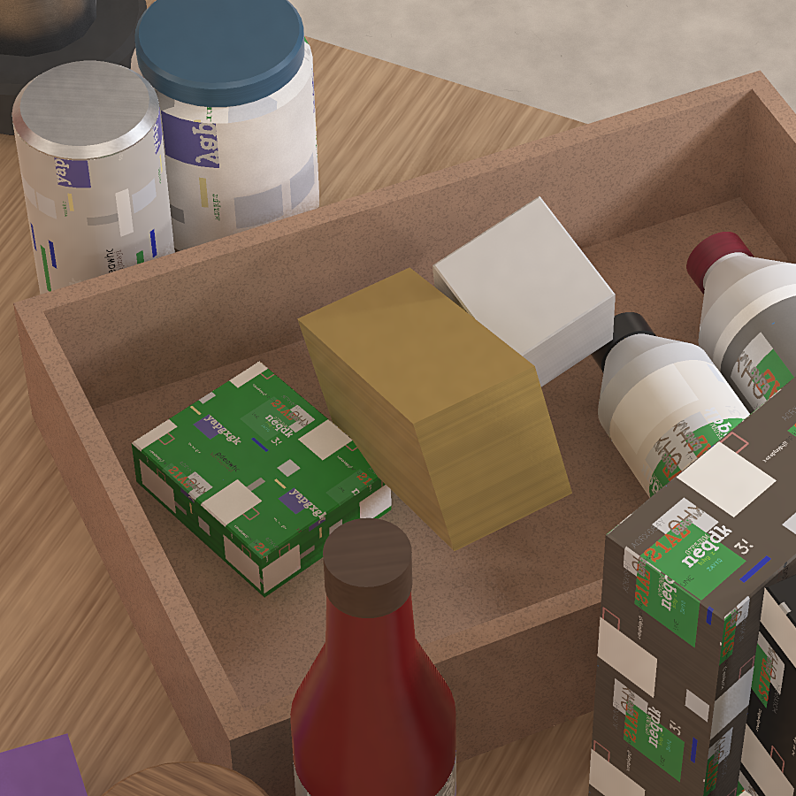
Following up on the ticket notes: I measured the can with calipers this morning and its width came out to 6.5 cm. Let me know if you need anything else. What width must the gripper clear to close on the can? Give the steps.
Actual size ~ 6.5 cm (as stated)
No estimate is needed, so the answer is 6.5 cm.
